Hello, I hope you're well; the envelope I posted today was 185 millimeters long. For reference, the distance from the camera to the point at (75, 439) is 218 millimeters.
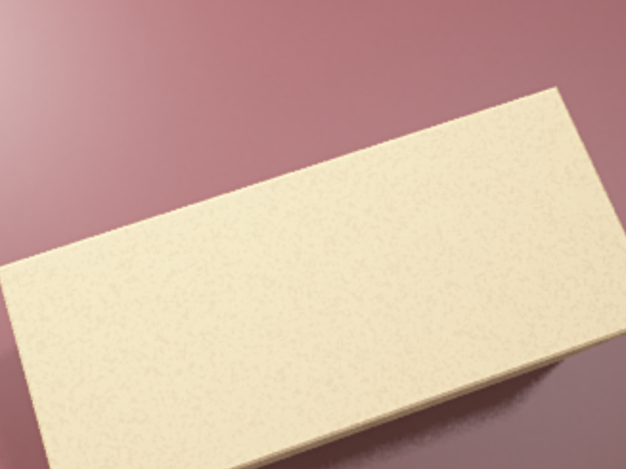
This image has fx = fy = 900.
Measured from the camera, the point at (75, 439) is 218 millimeters away.
